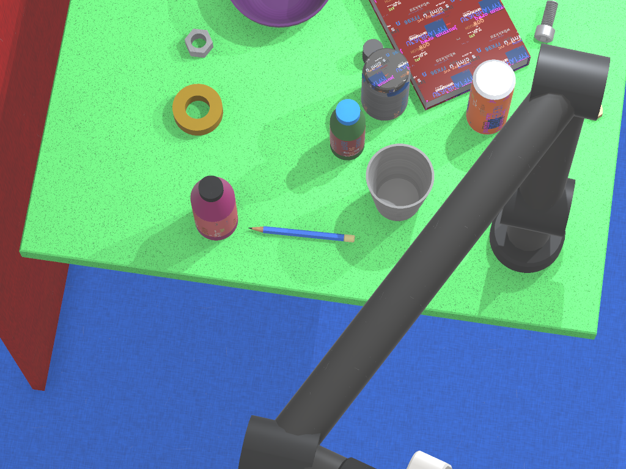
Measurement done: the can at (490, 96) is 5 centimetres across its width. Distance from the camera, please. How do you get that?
True size ≈ 5.0 cm (from the question)
Opposite edges: (469, 93), (510, 100)
Size in the image = √((510 − 469)² + (100 − 93)²) = 42 px
Focal length ≈ 2050 px
Depth = focal length × true size ÷ size in the image = 2050 × 5.0 ÷ 42 = 244.0 cm
